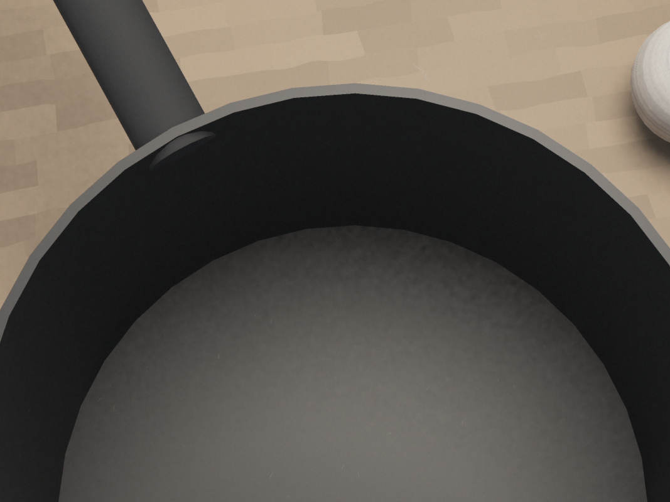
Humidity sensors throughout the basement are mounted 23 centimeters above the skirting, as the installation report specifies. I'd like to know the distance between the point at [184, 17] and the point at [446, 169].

~13.6 centimeters

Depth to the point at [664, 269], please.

~48 centimeters

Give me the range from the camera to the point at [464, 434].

~57.4 centimeters

